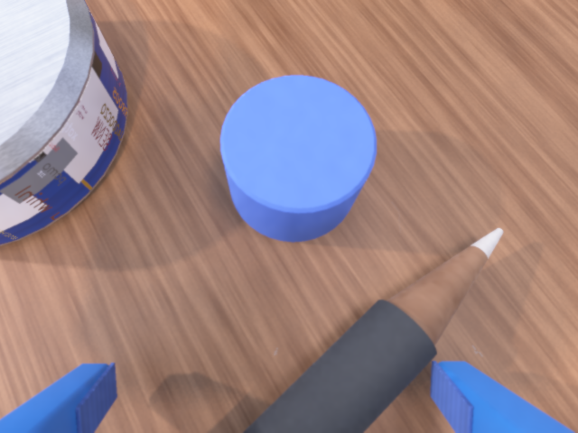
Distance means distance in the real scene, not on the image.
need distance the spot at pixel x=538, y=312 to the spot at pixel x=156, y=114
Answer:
13 centimetres
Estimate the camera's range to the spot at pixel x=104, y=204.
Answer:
12 centimetres
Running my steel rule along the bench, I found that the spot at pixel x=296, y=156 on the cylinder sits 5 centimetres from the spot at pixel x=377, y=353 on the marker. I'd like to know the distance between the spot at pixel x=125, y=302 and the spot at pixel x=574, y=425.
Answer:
12 centimetres
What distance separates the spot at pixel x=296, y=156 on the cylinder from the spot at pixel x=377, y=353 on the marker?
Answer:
5 centimetres
